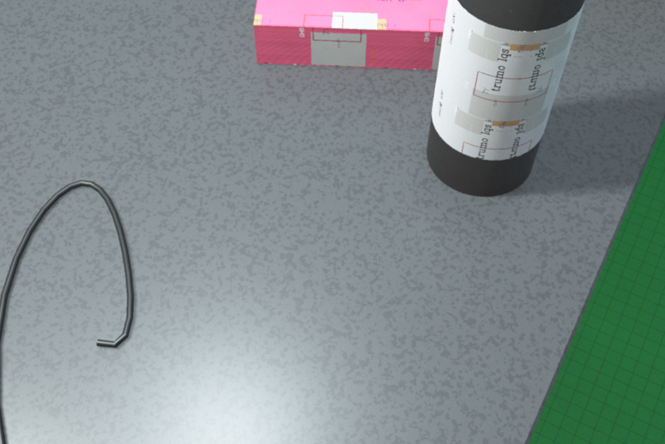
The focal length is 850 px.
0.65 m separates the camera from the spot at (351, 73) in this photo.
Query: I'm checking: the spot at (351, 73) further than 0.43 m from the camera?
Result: yes
